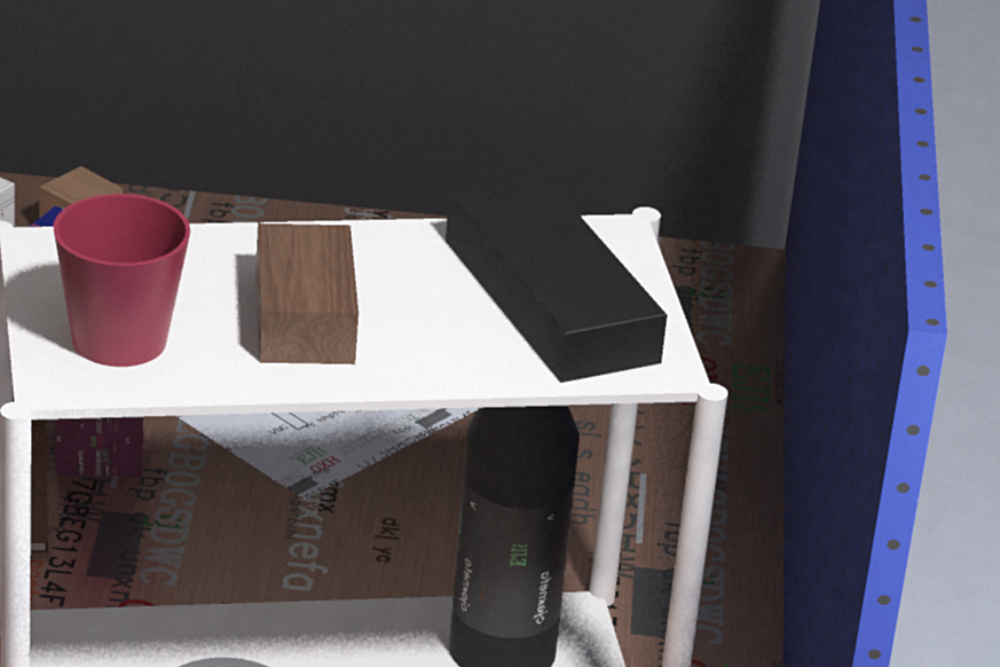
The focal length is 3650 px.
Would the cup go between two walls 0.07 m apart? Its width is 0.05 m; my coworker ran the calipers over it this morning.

Yep

